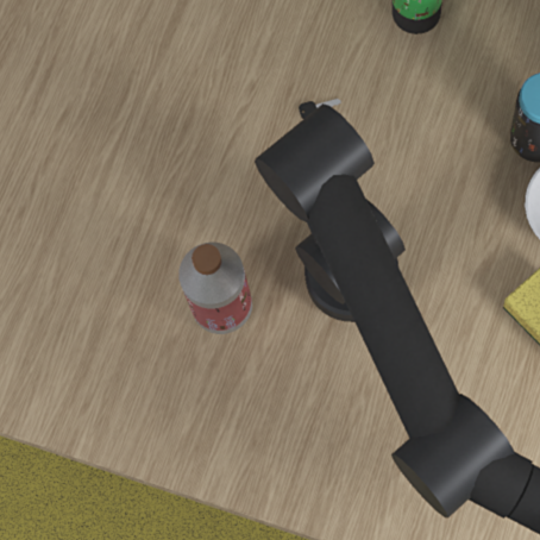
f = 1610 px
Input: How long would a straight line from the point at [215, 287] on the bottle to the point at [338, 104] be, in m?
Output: 0.33 m
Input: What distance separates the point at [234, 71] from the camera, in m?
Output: 1.93 m
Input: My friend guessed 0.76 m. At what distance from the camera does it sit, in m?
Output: 1.93 m
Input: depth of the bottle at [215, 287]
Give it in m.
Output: 1.71 m
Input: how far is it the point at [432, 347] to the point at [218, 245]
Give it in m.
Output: 0.29 m
